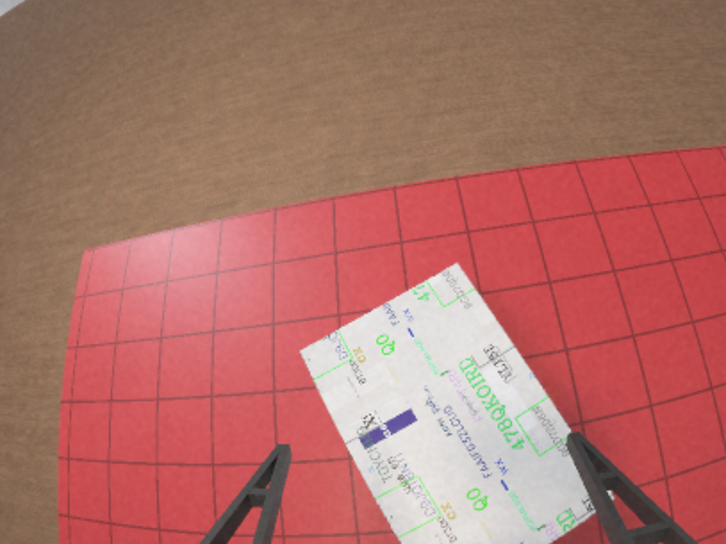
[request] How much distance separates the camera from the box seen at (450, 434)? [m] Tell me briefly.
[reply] Depth: 0.244 m.
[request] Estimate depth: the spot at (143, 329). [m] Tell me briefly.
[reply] Approximately 0.345 m.
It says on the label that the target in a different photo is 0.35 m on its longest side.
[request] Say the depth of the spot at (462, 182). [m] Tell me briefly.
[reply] Looks like 0.342 m.
